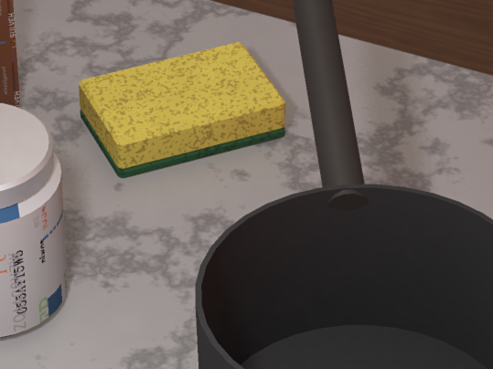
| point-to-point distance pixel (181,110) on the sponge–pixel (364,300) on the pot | 0.19 m |
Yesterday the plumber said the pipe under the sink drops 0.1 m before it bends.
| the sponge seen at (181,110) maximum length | 0.11 m |
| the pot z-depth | 1.3 m |
